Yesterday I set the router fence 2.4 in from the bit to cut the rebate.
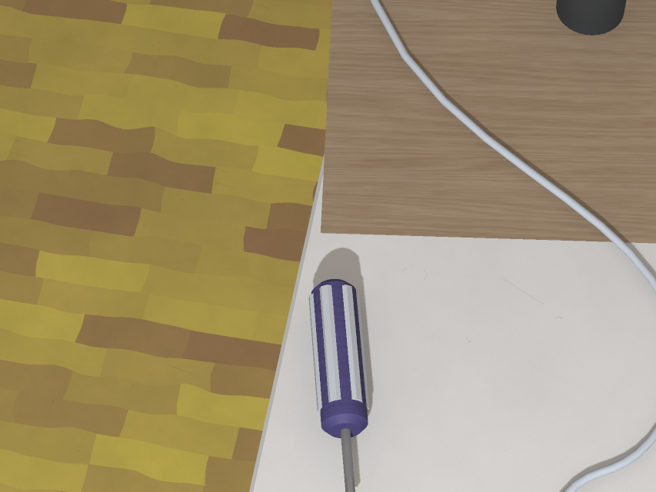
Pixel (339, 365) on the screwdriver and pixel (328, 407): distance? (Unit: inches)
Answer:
Roughly 0.8 in.
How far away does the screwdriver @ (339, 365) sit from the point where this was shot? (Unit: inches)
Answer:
I'd estimate 36.5 in.
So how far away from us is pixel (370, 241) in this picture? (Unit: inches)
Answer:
It's roughly 38.8 in from the lens.
